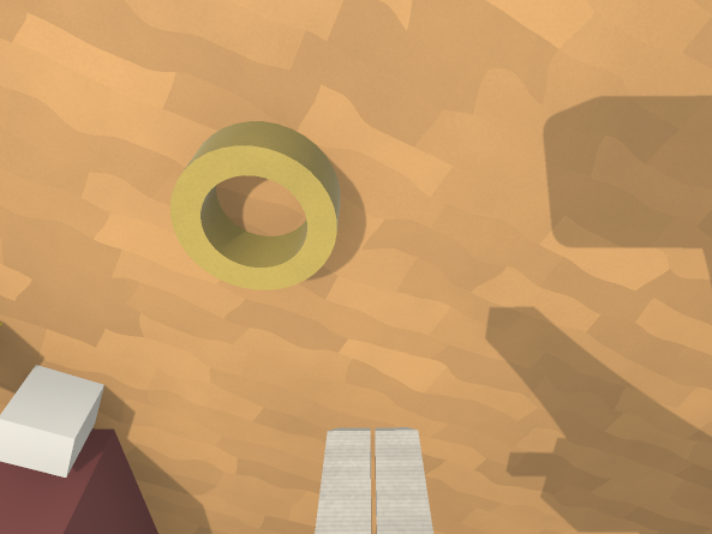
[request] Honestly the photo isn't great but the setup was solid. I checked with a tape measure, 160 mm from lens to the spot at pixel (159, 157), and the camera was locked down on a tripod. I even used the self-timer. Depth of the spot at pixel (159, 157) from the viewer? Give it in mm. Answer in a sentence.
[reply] The distance between the lens and the spot at pixel (159, 157) is 160 mm.
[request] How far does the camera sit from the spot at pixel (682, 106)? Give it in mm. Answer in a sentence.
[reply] The camera sees the spot at pixel (682, 106) at a depth of 146 mm.
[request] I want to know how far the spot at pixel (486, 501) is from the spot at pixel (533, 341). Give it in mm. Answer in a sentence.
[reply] Taking depth into account, the spot at pixel (486, 501) and the spot at pixel (533, 341) are 101 mm apart.
